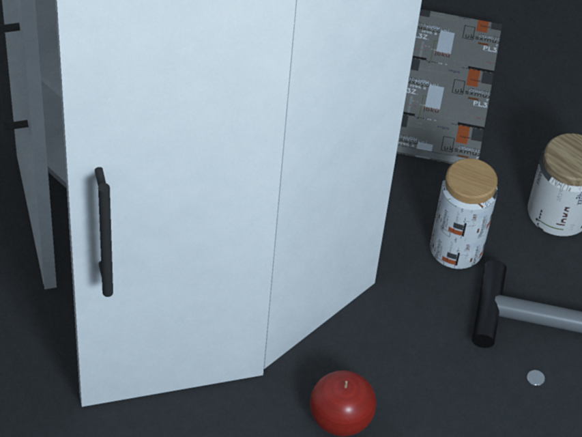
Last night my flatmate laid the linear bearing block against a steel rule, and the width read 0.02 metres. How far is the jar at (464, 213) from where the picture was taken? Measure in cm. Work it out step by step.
True size ≈ 6.3 cm
Edges: (437, 208), (490, 218)
Size in pixels = √((490 − 437)² + (218 − 208)²) = 54 px
Focal length ≈ 1780 px
Distance = focal length × true size / size in pixels = 1780 × 6.3 / 54 = 207.7 cm
